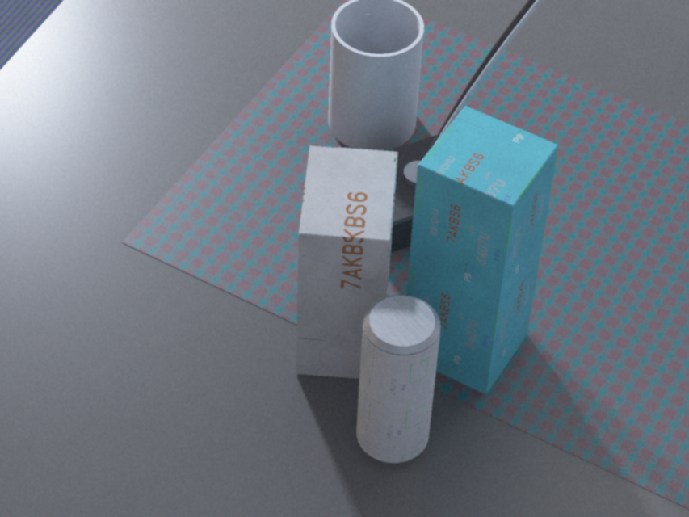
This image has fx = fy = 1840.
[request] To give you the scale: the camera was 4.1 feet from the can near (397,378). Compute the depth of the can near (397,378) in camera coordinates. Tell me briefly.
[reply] The camera is 4.1 feet from the can near (397,378).
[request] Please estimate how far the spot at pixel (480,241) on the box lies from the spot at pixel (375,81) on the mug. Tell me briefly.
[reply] It comes to 0.9 feet.
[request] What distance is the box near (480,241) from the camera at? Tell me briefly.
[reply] The depth is 4.1 feet.
